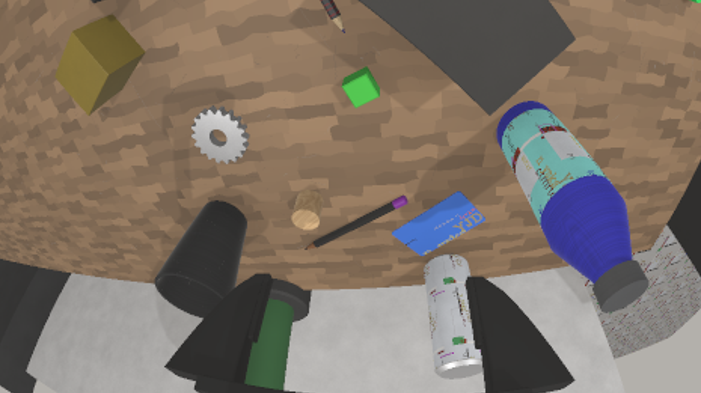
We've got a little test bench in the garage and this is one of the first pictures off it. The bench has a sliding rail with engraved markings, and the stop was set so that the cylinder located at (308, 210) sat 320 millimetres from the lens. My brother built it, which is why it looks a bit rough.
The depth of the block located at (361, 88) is 241 millimetres.
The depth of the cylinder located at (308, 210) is 320 millimetres.
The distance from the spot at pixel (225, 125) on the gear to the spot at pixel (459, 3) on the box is 228 millimetres.
